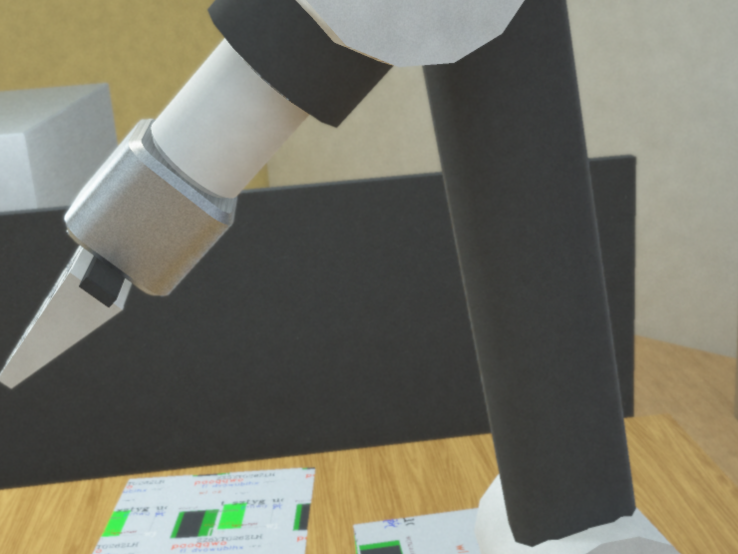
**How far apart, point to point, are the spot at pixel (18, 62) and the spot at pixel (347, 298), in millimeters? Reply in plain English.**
The vector from the spot at pixel (18, 62) to the spot at pixel (347, 298) has a length of 3331 millimeters.

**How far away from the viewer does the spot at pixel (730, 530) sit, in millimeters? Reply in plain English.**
The camera is separated from the spot at pixel (730, 530) by 893 millimeters.

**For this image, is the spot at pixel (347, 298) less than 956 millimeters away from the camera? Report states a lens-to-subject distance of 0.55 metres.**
yes

